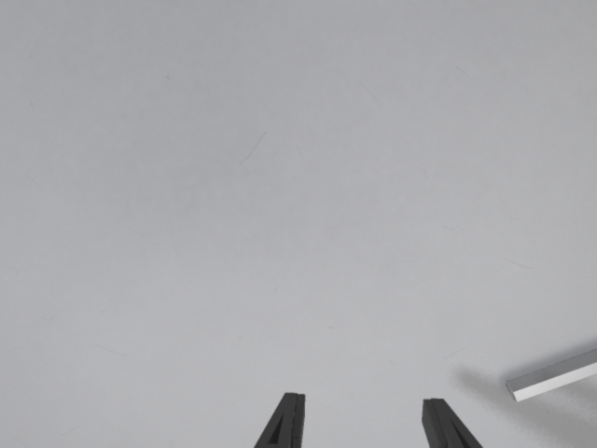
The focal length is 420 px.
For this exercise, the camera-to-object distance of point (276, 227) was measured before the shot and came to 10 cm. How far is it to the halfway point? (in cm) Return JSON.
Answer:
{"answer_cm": 5}
